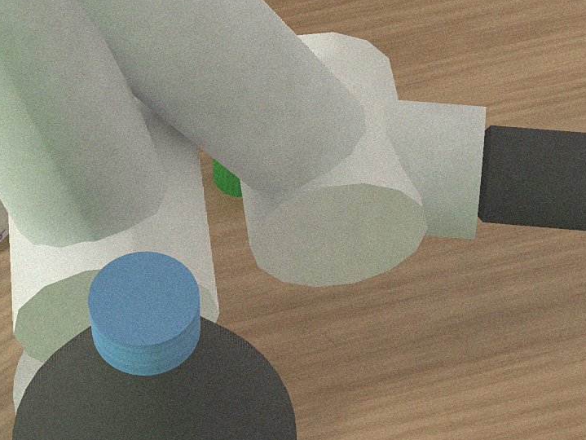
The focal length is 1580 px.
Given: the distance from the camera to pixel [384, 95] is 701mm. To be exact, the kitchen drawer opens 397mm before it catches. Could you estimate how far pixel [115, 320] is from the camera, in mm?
420mm.
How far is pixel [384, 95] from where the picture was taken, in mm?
The depth is 701mm.
